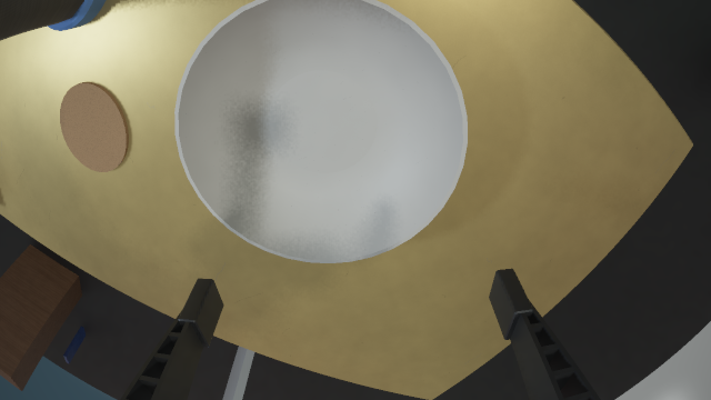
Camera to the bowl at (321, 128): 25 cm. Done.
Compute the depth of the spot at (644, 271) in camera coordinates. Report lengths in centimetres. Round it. 160 cm.
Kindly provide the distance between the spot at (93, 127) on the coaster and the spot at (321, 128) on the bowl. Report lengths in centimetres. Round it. 22 cm.
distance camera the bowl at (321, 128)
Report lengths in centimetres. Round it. 25 cm.
